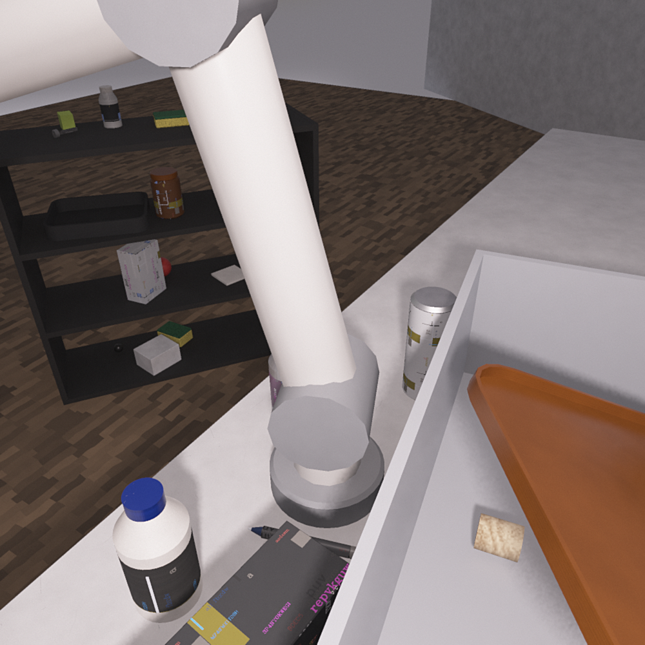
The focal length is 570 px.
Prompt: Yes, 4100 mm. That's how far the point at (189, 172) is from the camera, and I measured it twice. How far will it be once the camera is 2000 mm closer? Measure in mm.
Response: 2100

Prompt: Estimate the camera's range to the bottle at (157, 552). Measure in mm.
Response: 527

